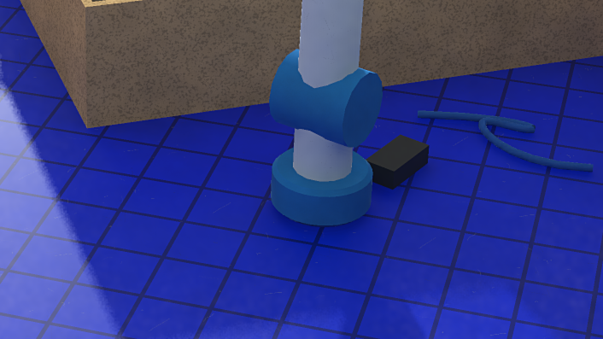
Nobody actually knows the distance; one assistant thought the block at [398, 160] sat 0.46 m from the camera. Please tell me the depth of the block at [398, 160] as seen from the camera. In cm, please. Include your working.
Actual span ≈ 3.4 cm
Opposite edges: (386, 144), (410, 176)
Span in the image = √((410 - 386)² + (176 - 144)²) = 40 px
Focal length ≈ 1780 px
Distance from the camera = focal length × actual span / span in the image = 1780 × 3.4 / 40 = 151.3 cm
